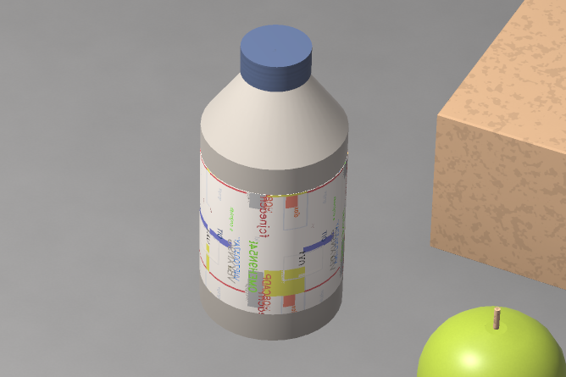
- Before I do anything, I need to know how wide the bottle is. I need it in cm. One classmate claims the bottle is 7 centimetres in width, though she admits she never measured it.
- 6 centimetres
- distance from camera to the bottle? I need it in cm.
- 155 centimetres
